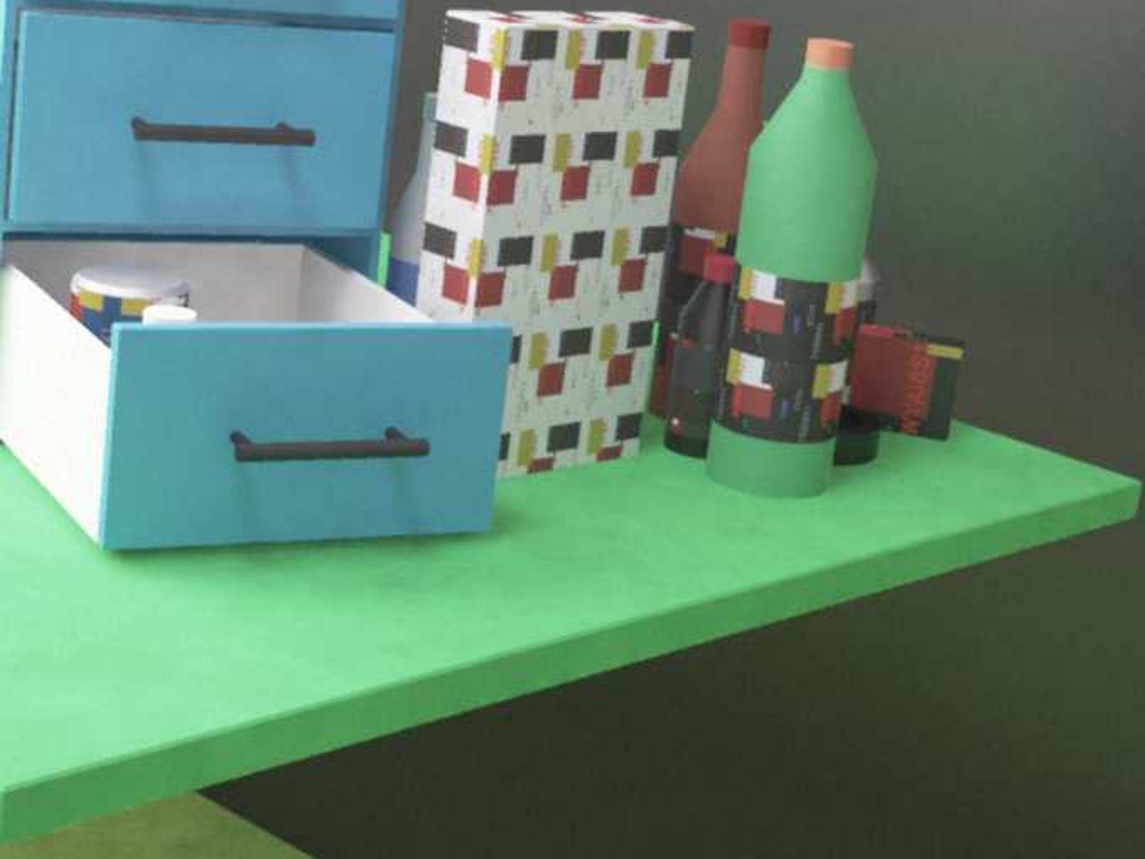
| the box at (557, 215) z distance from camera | 168 centimeters. |
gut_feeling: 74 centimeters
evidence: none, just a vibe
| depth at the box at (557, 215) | 168 centimeters. |
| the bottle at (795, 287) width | 9 centimeters. |
